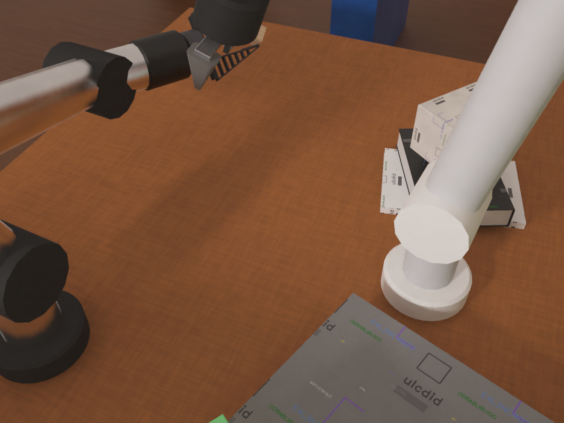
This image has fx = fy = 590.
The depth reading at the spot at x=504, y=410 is 0.56 meters.
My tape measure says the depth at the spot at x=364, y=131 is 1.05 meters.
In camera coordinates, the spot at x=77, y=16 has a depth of 2.79 meters.
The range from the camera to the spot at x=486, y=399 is 0.62 meters.
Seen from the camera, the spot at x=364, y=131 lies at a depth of 1.05 meters.
